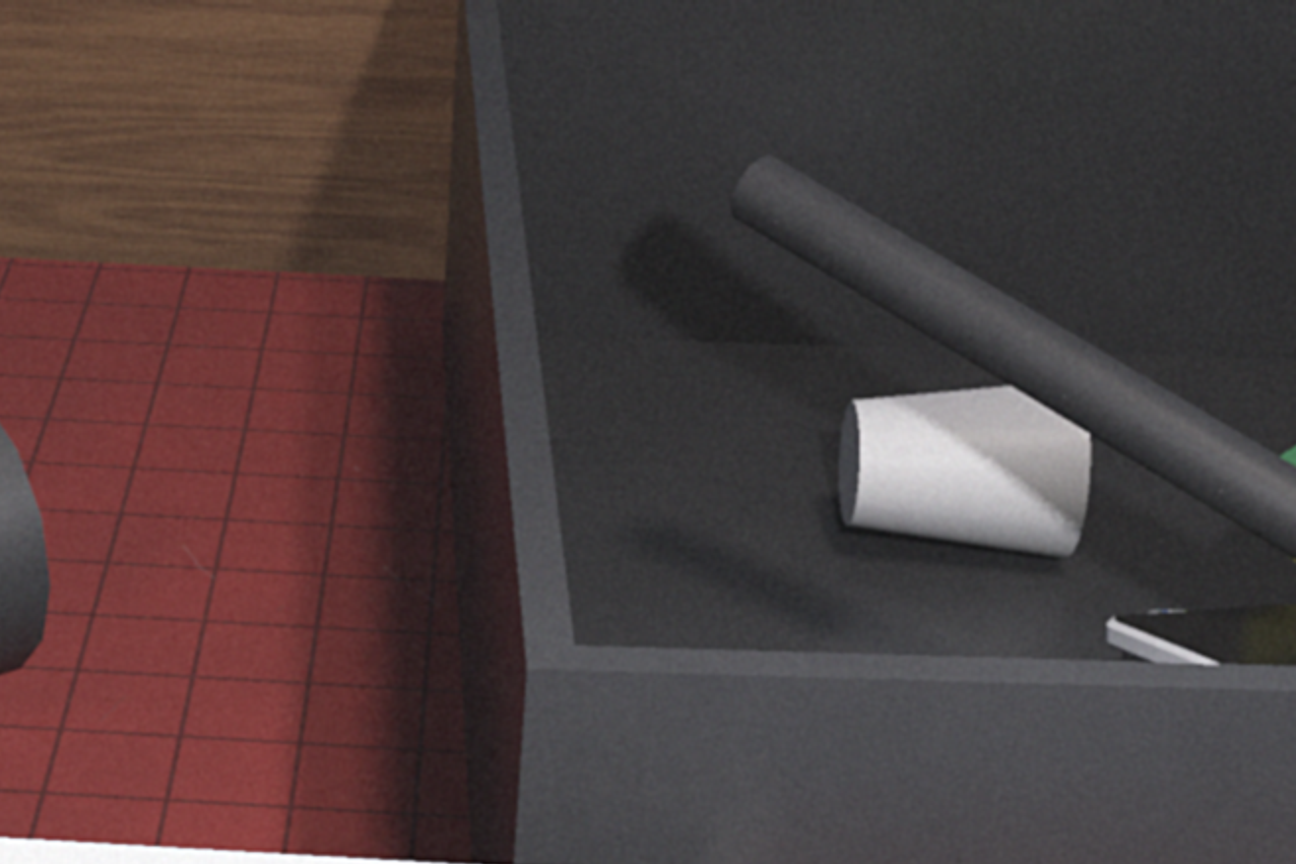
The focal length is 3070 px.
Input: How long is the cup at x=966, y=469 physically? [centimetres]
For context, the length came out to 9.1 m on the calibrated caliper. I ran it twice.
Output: I think there's been a mix-up: it looks like 9.1 cm, not 9.1 m.
